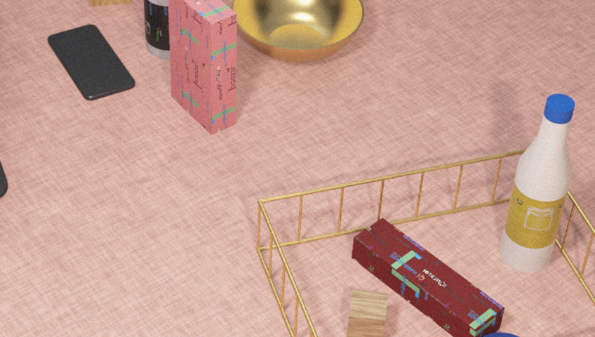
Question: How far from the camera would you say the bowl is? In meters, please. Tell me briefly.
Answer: Around 1.8 m.

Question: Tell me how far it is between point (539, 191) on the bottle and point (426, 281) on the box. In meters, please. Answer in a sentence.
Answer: My estimate is 0.16 m.

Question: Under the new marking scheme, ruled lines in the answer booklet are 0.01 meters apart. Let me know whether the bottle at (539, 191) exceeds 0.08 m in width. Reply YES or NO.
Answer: NO

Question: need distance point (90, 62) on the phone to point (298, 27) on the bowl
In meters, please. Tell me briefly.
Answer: About 0.3 m, straight-line.

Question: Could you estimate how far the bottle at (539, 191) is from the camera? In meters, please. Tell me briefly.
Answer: Approximately 1.39 m.

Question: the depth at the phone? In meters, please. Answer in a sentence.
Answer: The depth is 1.72 m.

